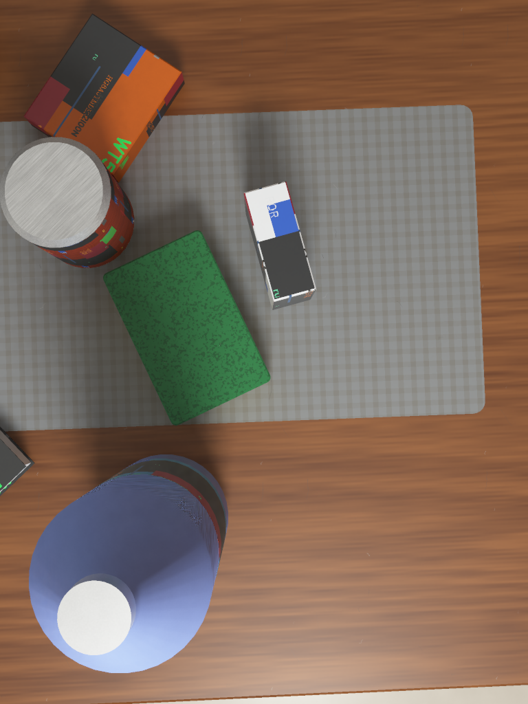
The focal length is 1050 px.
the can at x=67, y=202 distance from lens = 62 cm
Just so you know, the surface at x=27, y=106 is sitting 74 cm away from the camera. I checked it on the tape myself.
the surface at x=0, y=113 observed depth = 74 cm
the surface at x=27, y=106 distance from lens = 74 cm
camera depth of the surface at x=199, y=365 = 70 cm
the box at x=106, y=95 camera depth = 71 cm
